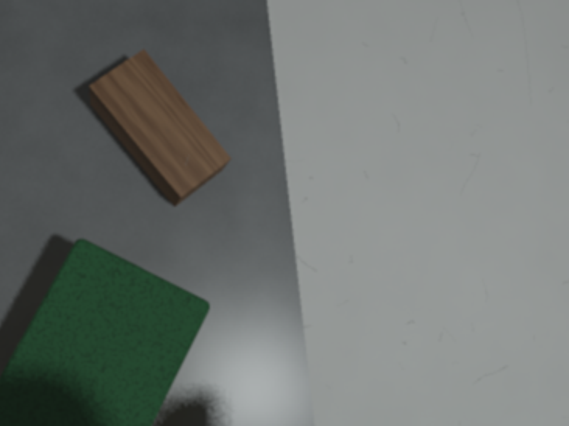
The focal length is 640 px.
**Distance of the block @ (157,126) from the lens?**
The block @ (157,126) sits about 27.1 cm away.

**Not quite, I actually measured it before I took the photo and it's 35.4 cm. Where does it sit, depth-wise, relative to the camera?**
Depth: 35.4 cm.

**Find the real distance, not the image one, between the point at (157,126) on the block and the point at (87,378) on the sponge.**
Straight line: 13.8 cm.

